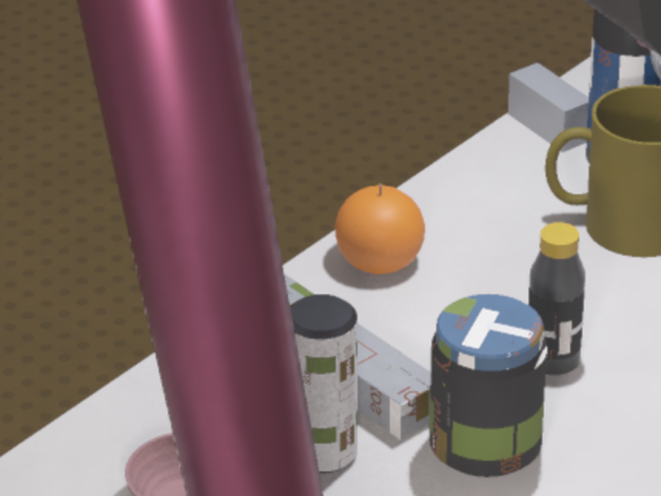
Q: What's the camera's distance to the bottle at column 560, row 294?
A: 6.9ft.
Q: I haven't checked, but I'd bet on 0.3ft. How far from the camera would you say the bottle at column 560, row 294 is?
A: 6.9ft.
